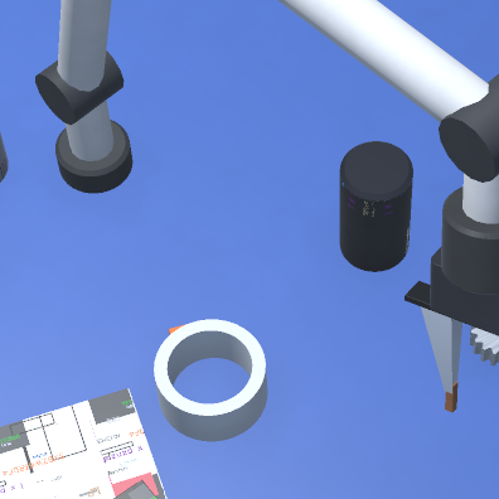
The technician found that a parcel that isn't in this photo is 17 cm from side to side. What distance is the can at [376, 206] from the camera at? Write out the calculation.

Real size ~ 6.3 cm
Opposite edges: (340, 206), (410, 206)
Size in pixels = 410 - 340 = 70 px
Focal length ~ 1780 px
Depth = focal length * real size / size in pixels = 1780 * 6.3 / 70 = 160.2 cm
